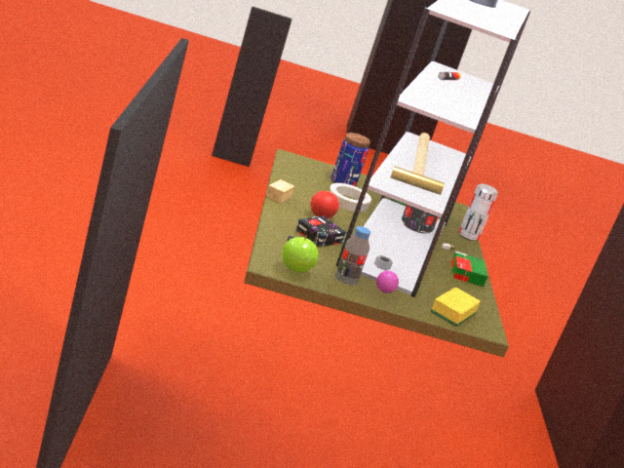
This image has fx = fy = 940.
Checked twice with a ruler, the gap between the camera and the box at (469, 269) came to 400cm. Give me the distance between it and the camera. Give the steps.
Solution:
Depth ≈ 400.0 cm (given)
So the depth is 400.0 cm.
